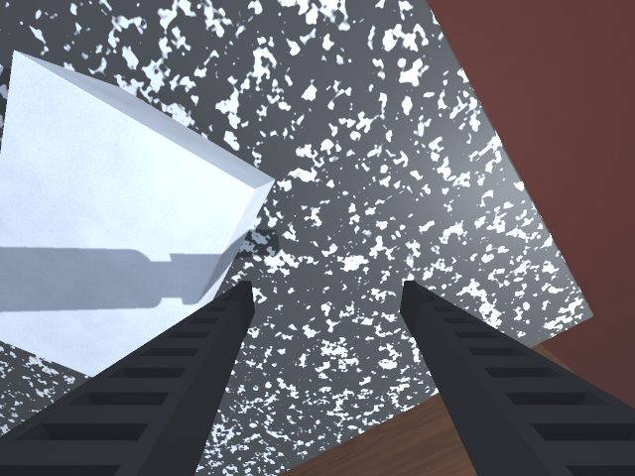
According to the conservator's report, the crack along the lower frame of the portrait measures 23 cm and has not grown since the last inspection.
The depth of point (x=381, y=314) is 18 cm.
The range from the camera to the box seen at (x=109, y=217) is 11 cm.
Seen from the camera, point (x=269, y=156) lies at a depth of 15 cm.
